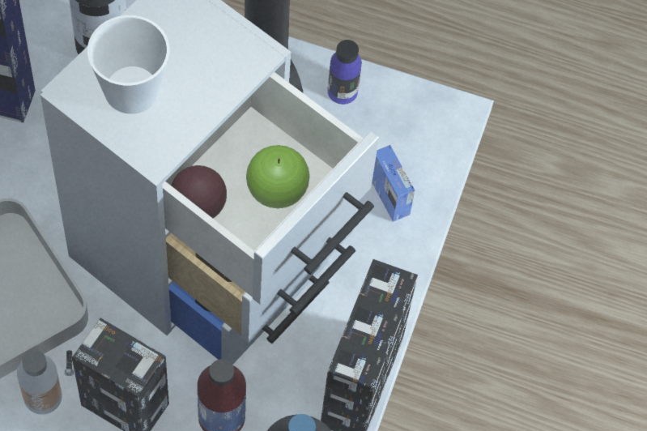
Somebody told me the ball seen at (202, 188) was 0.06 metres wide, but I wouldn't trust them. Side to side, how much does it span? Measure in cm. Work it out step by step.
Distance ≈ 210.2 cm
Opposite edges: (183, 170), (224, 203)
Span in the image = sqrt((224 - 183)^2 + (203 - 170)^2) = 53 px
Focal length ≈ 1820 px
Real span = distance * span in the image / focal length = 210.2 * 53 / 1820 = 6.1 cm
